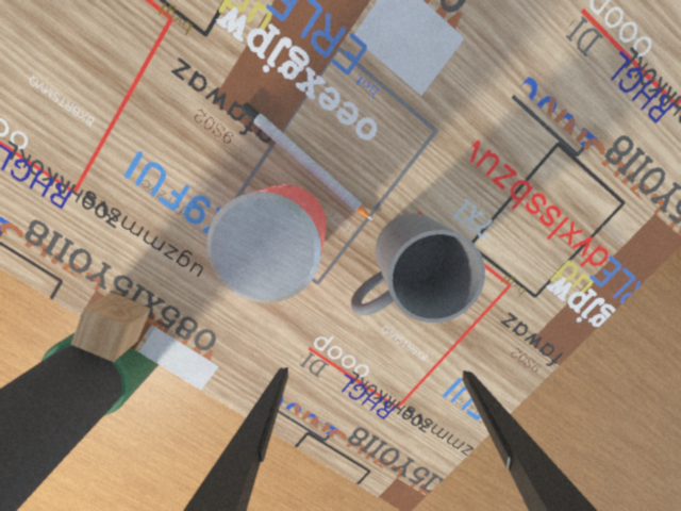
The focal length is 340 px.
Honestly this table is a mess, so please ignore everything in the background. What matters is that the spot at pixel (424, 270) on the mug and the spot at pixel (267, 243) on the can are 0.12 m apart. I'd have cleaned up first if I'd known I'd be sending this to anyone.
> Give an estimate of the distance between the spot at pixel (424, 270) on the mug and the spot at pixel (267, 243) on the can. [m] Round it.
0.12 m
